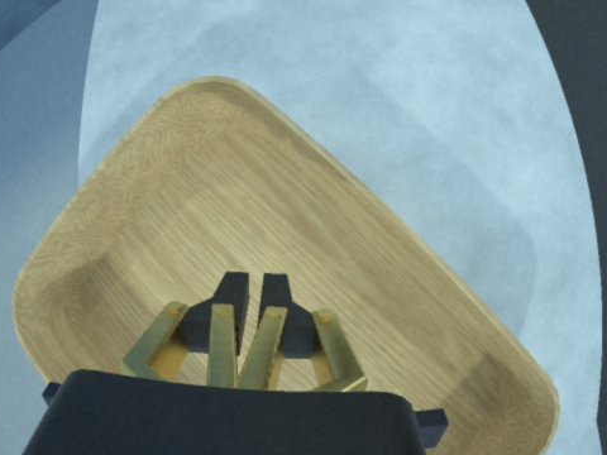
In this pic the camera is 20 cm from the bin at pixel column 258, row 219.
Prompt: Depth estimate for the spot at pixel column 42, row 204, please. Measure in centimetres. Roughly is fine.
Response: 21 cm.

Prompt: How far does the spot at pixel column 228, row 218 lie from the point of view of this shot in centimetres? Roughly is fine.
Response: 20 cm.

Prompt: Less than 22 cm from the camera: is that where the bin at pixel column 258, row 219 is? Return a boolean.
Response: True

